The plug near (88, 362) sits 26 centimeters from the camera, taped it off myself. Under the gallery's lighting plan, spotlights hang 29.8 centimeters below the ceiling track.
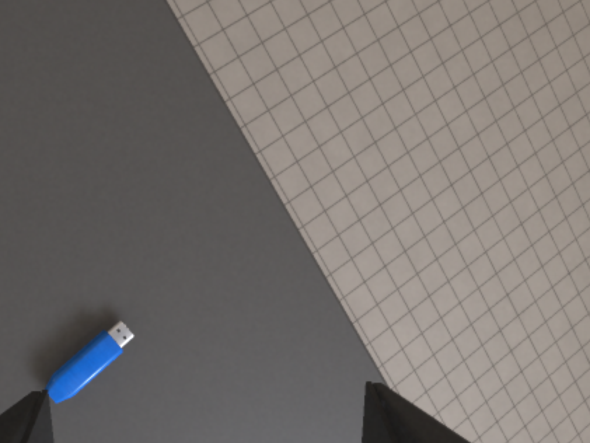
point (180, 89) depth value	28.5 centimeters
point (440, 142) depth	138.2 centimeters
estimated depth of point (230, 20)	120.5 centimeters
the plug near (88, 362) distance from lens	26 centimeters
